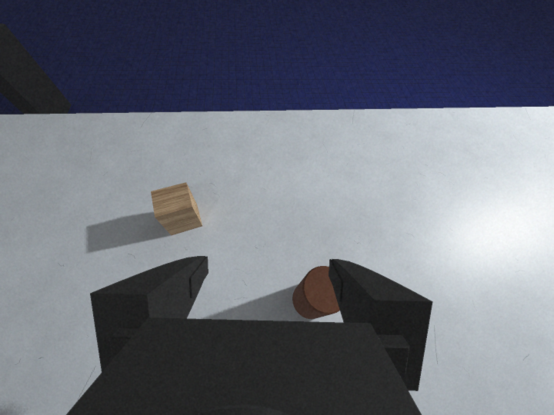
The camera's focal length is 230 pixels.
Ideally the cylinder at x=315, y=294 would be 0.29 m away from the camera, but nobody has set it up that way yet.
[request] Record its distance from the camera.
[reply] 0.218 m.
